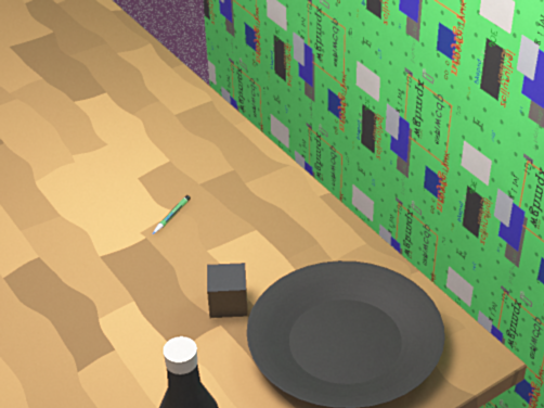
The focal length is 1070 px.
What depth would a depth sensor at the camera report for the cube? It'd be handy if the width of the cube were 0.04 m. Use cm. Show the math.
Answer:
Real size ≈ 4.7 cm
Opposite edges: (207, 291), (246, 289)
Size in the image = √((246 - 207)² + (291 - 289)²) = 39 px
Distance = focal length · real size / size in the image = 1070 · 4.7 / 39 = 128.9 cm
